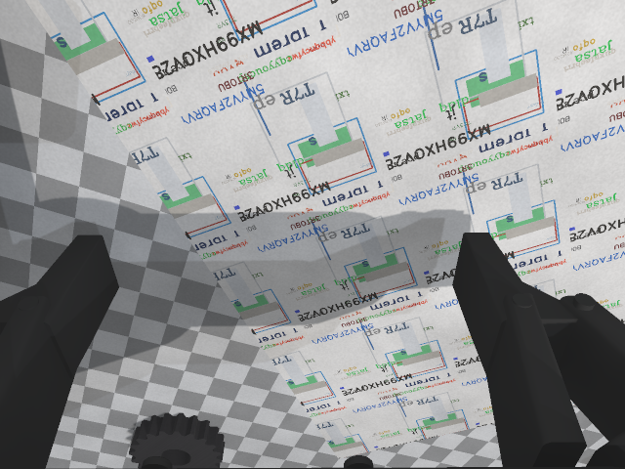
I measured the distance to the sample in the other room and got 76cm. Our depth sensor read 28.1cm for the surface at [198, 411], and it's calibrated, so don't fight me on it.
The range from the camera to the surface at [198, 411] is 28.1cm.
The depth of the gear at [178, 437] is 27.5cm.
